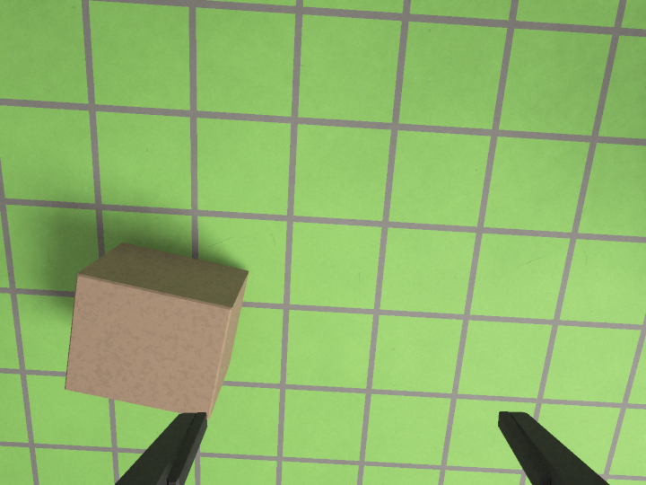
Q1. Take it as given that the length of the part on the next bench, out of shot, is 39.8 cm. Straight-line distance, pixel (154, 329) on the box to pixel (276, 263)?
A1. About 7.2 cm, straight-line.

